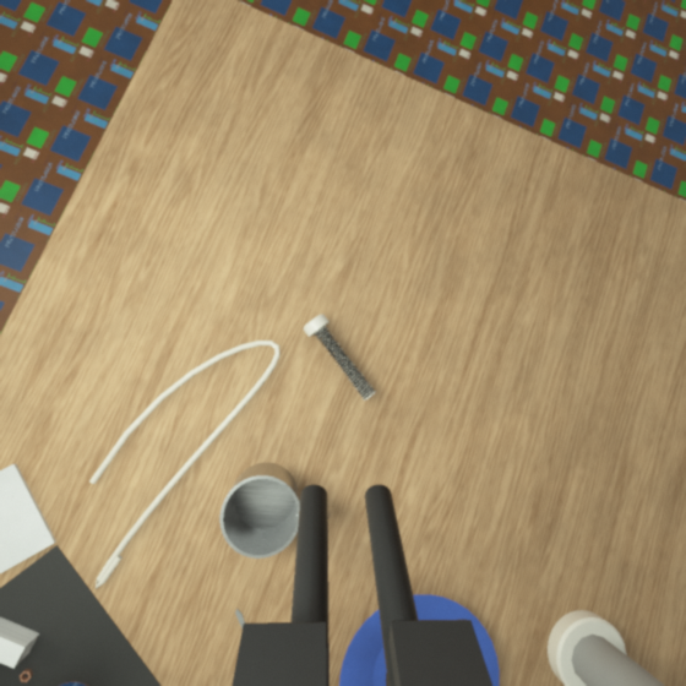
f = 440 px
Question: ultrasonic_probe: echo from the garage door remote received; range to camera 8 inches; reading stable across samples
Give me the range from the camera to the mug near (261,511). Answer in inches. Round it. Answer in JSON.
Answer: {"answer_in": 20}

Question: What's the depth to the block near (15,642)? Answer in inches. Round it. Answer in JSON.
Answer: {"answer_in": 18}

